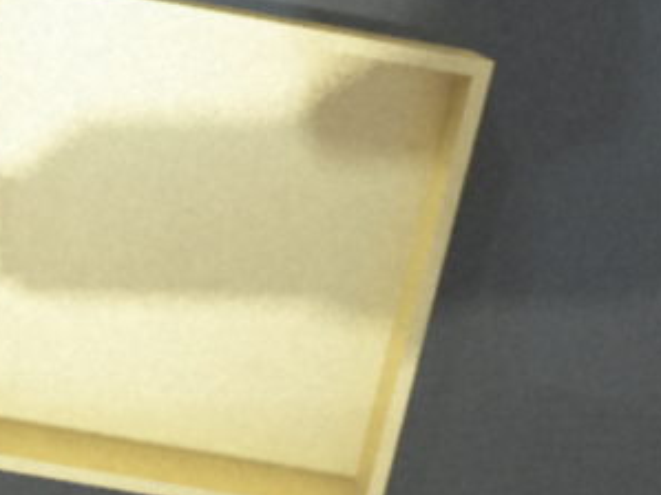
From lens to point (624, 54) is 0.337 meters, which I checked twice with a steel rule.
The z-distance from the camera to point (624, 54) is 0.337 meters.
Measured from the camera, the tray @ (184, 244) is 0.336 meters away.
